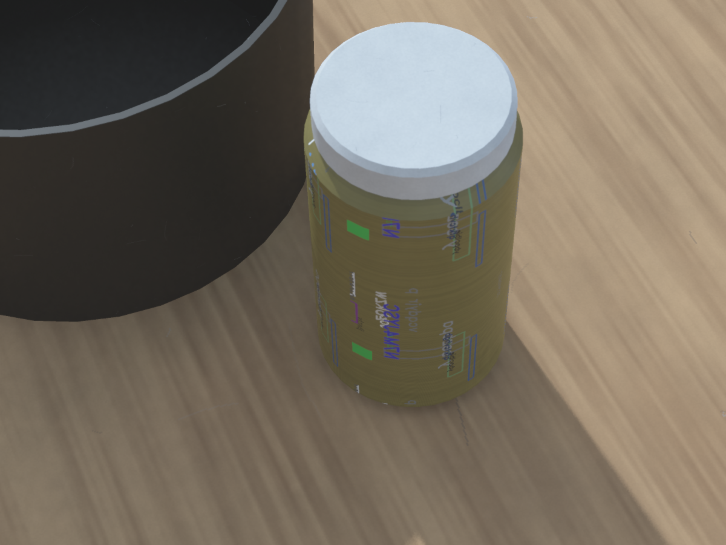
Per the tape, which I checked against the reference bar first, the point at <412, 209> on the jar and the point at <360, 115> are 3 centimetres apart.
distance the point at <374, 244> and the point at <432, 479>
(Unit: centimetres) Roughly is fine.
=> 10 centimetres
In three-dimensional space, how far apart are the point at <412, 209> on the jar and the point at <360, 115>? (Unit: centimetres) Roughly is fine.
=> Straight line: 3 centimetres.
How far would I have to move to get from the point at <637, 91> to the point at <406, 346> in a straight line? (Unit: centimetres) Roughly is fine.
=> Straight line: 17 centimetres.
